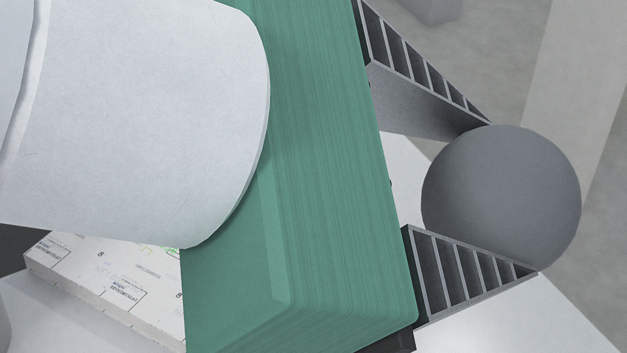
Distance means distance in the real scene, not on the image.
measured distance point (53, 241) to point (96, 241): 3.1 centimetres
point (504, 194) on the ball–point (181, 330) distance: 31.7 centimetres
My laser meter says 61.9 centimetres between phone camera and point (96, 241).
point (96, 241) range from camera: 61.9 centimetres
